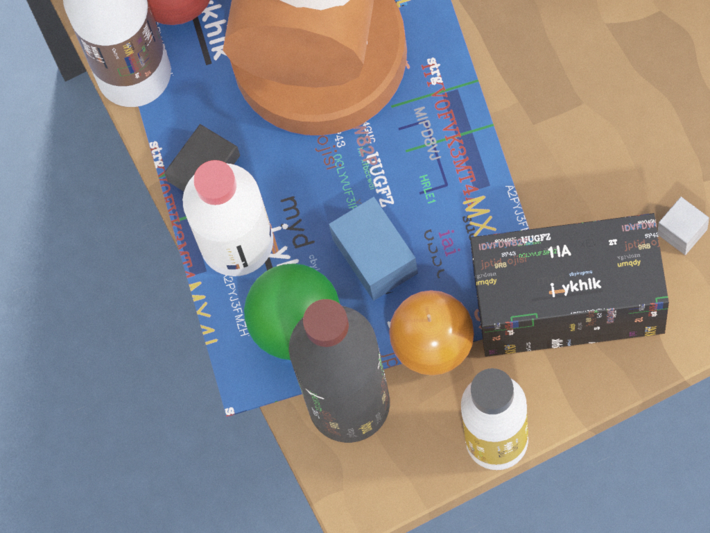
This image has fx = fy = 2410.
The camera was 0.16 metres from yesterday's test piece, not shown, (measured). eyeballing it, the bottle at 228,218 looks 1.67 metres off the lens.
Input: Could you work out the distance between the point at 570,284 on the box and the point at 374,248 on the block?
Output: 0.16 metres
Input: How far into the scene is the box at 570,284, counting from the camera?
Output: 1.76 metres
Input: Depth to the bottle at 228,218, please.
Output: 1.77 metres
